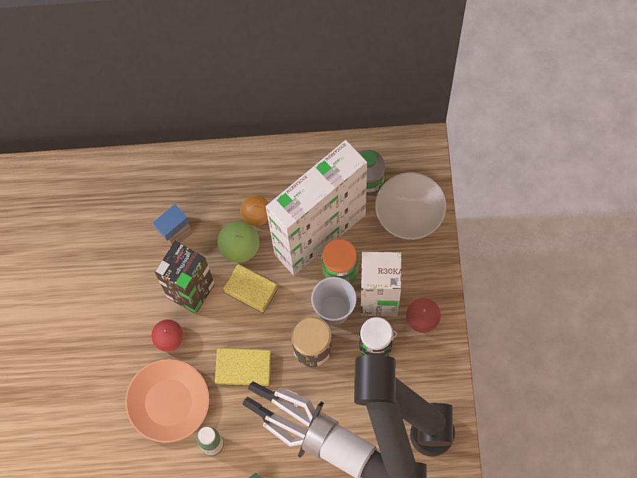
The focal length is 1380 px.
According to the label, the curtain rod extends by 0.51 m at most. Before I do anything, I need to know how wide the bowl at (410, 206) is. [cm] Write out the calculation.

Distance from the camera ≈ 270.1 cm
Endpoints: (375, 205), (445, 205)
Apparent span = 445 - 375 = 70 px
Actual span = distance from the camera * apparent span / focal length = 270.1 * 70 / 1380 = 13.7 cm
